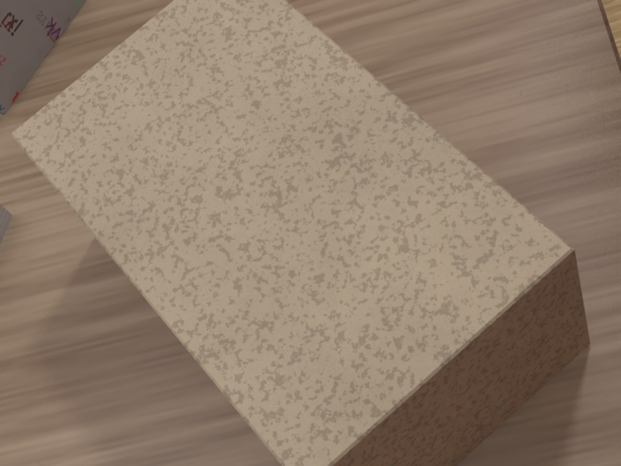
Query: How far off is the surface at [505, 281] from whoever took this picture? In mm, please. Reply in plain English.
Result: In camera coordinates, the surface at [505, 281] has a depth of 343mm.
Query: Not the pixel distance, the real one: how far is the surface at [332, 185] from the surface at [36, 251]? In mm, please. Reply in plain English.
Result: The segment joining the surface at [332, 185] and the surface at [36, 251] has a length of 173mm.
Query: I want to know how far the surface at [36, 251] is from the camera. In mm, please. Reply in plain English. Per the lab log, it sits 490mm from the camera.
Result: The z-distance from the camera to the surface at [36, 251] is 490mm.
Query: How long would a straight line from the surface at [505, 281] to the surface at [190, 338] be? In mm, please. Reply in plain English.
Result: The straight-line distance between the surface at [505, 281] and the surface at [190, 338] is 99mm.
